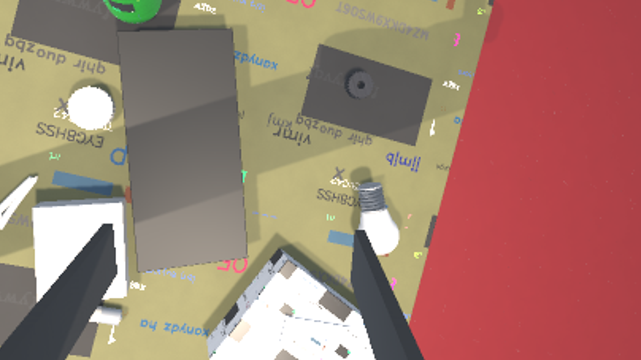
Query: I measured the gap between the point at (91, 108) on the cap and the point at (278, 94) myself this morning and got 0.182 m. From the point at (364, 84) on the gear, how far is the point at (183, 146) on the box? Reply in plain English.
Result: Measured in 3D, the distance from the point at (364, 84) on the gear to the point at (183, 146) on the box is 0.201 m.
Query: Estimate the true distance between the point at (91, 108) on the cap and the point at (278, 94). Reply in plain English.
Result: The direct distance between the point at (91, 108) on the cap and the point at (278, 94) works out to 0.182 m.
